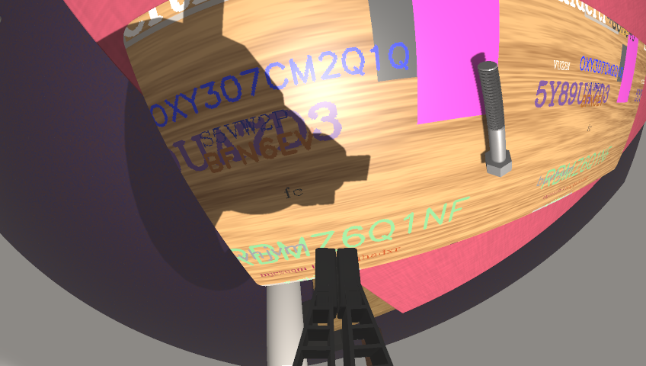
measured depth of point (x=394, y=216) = 17 centimetres
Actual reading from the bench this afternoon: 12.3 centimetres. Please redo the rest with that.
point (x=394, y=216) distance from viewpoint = 12.3 centimetres
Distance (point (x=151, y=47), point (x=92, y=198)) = 125.9 centimetres
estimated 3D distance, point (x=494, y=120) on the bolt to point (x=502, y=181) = 5.7 centimetres
